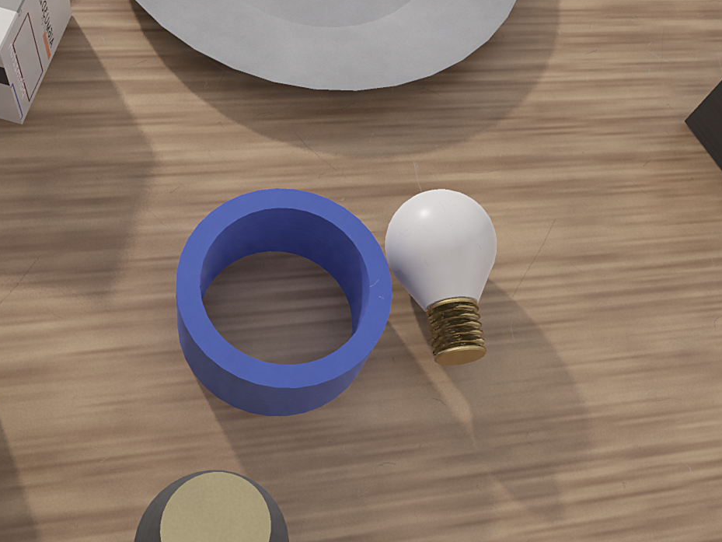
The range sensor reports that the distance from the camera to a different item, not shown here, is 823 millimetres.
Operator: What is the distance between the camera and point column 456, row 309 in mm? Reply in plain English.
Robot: It's roughly 413 millimetres from the lens.
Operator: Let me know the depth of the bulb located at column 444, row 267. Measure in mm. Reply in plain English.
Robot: 411 millimetres from the camera.
